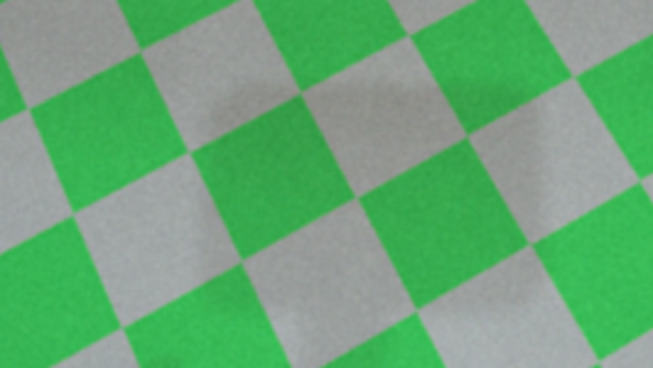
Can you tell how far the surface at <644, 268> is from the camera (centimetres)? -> roughly 18 cm
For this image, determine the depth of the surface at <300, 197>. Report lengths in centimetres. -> roughly 19.8 cm
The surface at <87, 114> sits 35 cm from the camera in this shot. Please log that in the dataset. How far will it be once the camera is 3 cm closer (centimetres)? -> 32 cm
